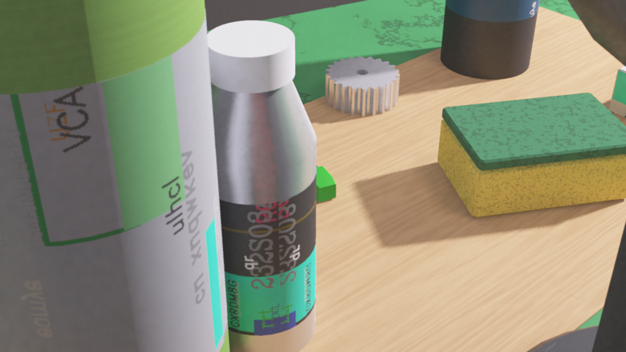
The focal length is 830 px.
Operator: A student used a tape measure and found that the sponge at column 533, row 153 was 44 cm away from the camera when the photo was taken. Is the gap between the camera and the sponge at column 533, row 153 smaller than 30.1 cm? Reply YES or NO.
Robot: NO
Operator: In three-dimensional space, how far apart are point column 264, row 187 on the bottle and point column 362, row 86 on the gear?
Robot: roughly 24.2 cm
